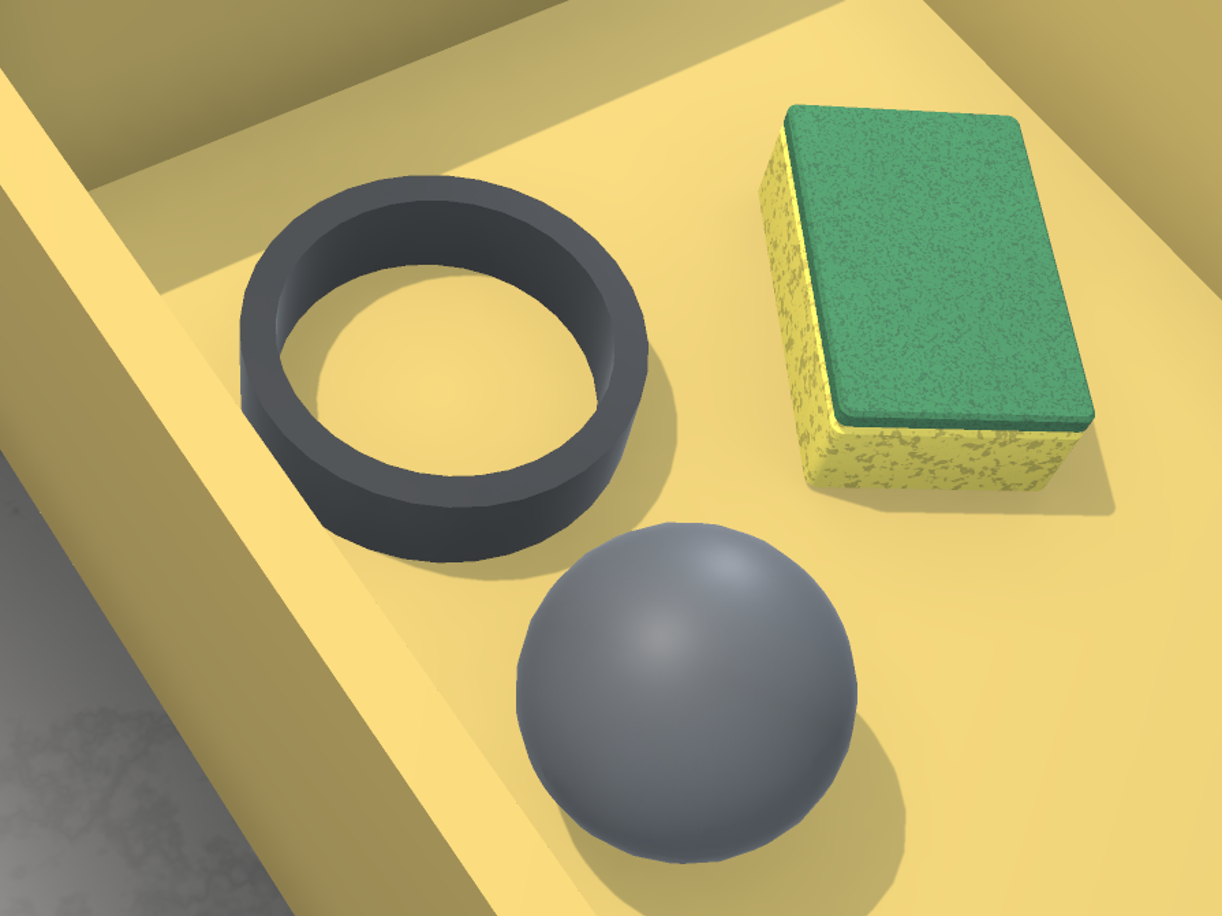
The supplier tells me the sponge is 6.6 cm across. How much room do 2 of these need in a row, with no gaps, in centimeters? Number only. 13.2
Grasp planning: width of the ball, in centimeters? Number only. 6.4
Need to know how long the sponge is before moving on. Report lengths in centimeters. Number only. 9.6
